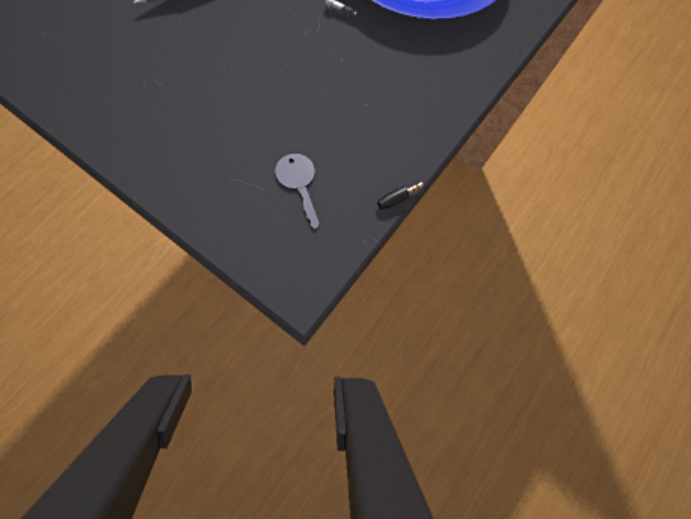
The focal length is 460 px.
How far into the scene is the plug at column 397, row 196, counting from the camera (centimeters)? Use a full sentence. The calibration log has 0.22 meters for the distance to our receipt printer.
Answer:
Along the camera's viewing axis, the plug at column 397, row 196 is 31.2 cm out.
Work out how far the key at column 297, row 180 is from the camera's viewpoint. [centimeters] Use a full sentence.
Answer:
The distance from the camera to the key at column 297, row 180 is 31.7 cm.
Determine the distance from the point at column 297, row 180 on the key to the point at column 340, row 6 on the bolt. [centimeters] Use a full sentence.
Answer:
The distance from the point at column 297, row 180 on the key to the point at column 340, row 6 on the bolt is 15.8 cm.
